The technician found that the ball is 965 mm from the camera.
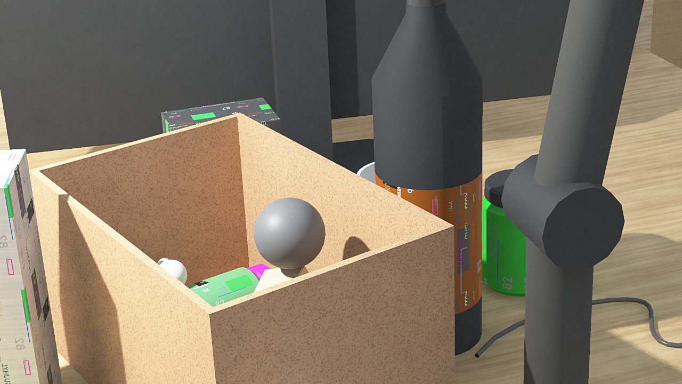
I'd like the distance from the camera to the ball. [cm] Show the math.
Depth ≈ 96.5 cm (given)
There's nothing to calculate: the depth is 96.5 cm.
